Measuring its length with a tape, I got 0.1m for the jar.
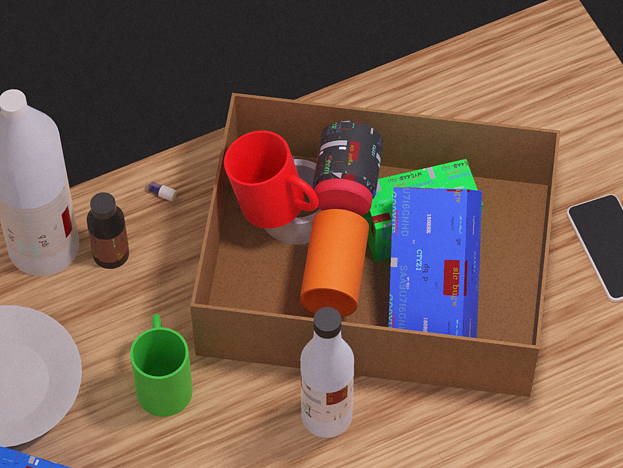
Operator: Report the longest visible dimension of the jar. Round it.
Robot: 0.1m
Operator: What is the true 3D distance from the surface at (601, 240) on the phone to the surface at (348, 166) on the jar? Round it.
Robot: 0.3m
